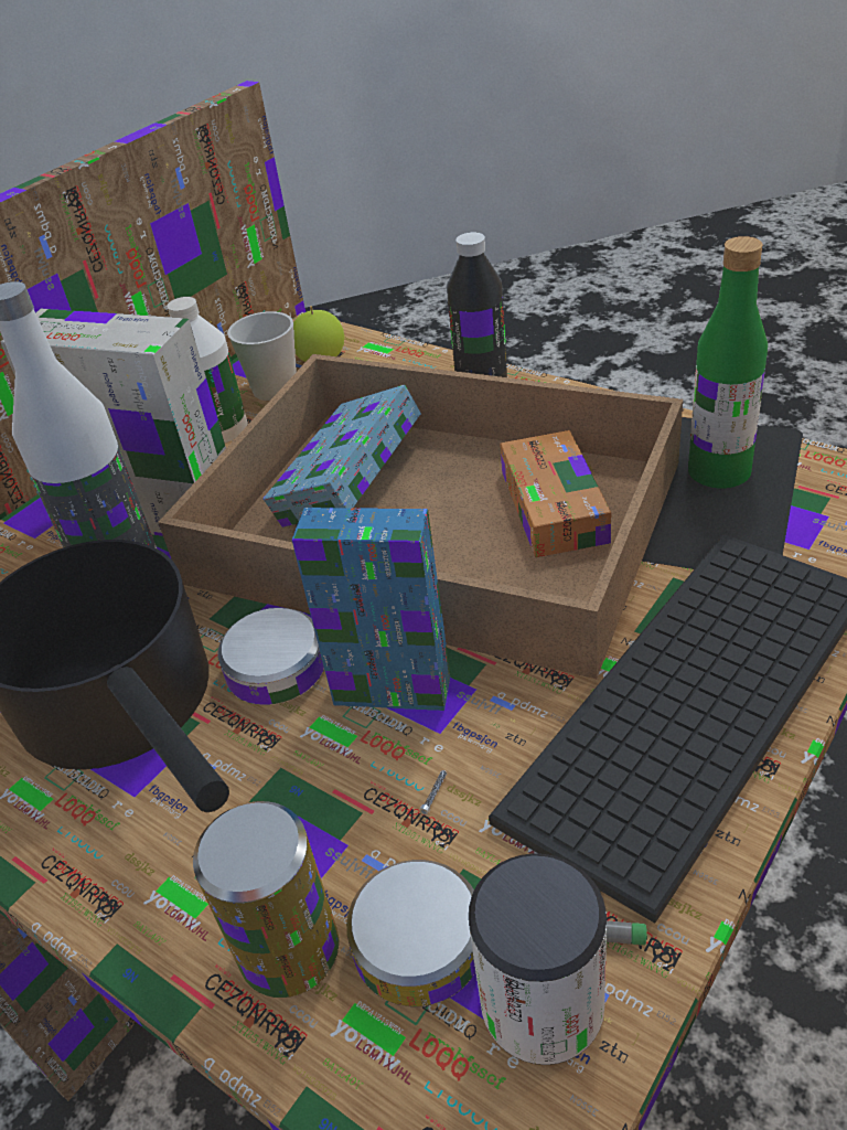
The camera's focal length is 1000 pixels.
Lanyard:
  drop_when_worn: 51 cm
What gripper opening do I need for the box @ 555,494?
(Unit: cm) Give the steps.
Distance from the camera ≈ 92.8 cm
Edges: (516, 508), (594, 478)
Span in the image = √((594 - 516)² + (508 - 478)²) = 84 px
True span = distance from the camera · span in the image / focal length = 92.8 · 84 / 1000 = 7.8 cm
